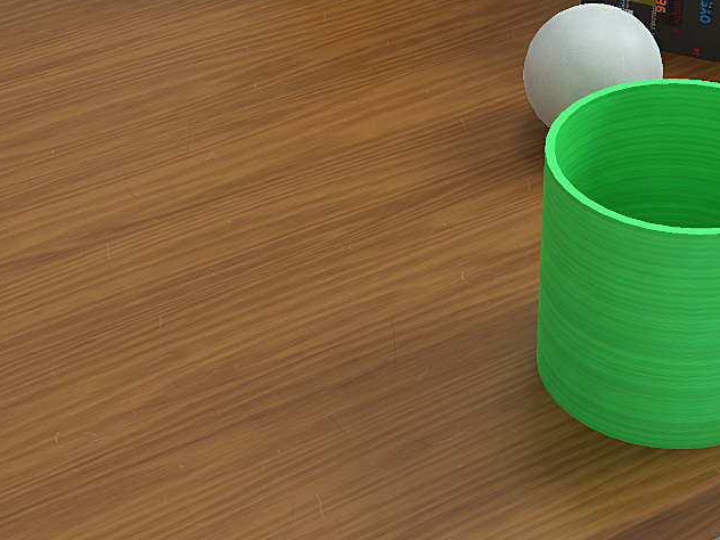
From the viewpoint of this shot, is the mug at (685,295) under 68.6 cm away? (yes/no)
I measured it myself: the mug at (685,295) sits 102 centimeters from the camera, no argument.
No
